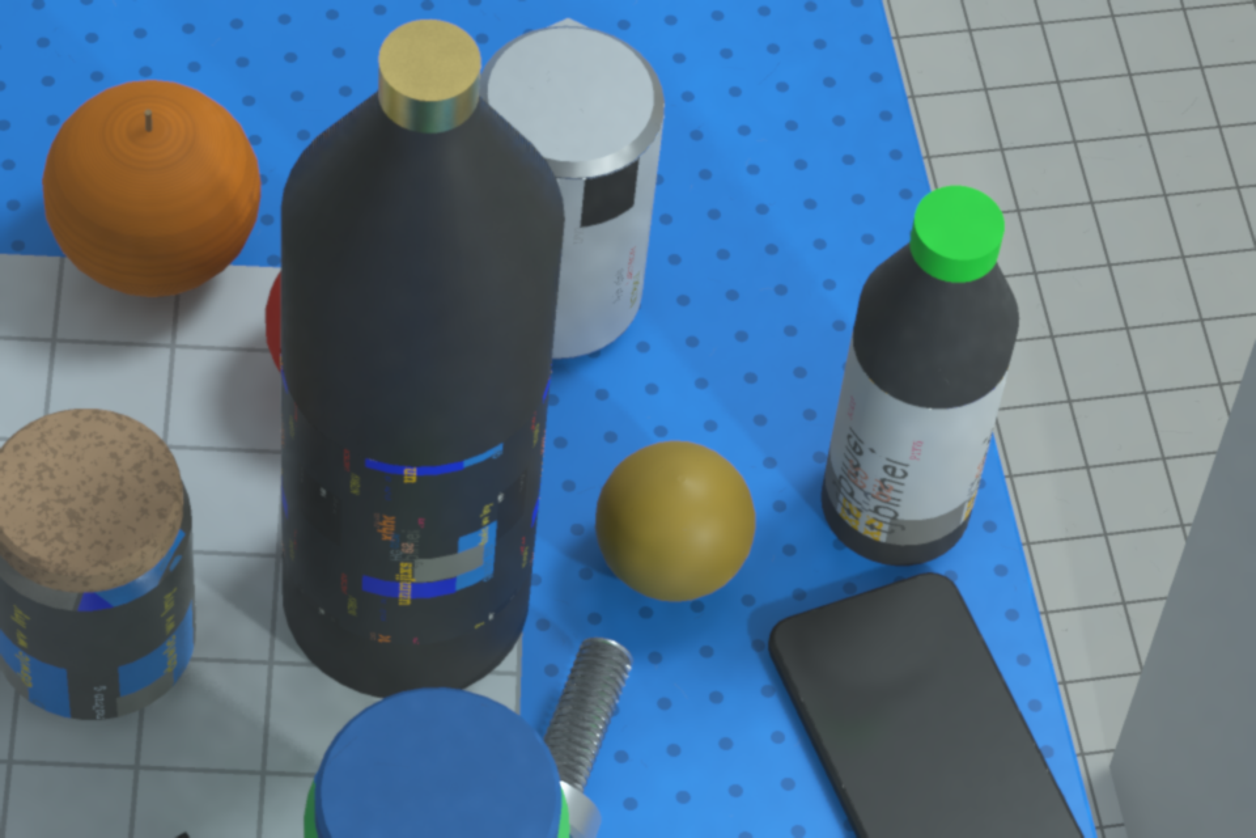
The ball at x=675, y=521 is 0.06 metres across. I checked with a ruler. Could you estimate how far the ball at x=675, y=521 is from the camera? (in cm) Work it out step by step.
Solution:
Physical size = 6.0 cm, as given
Edge pixels: (608, 476), (741, 565)
Size in pixels = sqrt((741 - 608)^2 + (565 - 476)^2) = 160 px
Focal length ≈ 4280 px
Distance = focal length * physical size / size in pixels = 4280 * 6.0 / 160 = 160.5 cm
